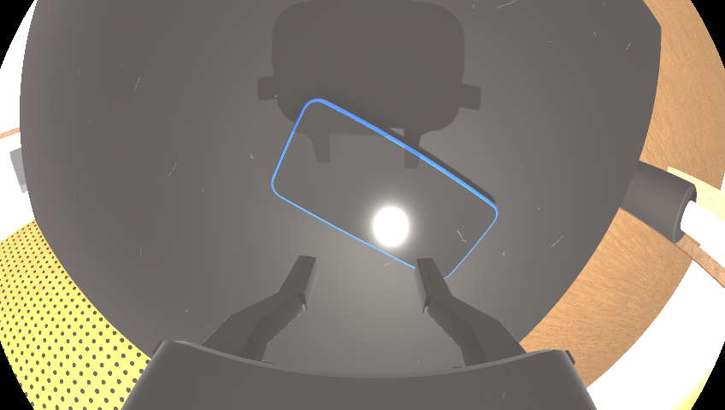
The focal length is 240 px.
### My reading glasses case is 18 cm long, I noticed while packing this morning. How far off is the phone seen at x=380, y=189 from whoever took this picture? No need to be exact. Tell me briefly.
Measured from the camera, the phone seen at x=380, y=189 is 15 cm away.

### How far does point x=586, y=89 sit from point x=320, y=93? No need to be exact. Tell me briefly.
Going straight from point x=320, y=93 to point x=586, y=89 covers 20 cm.

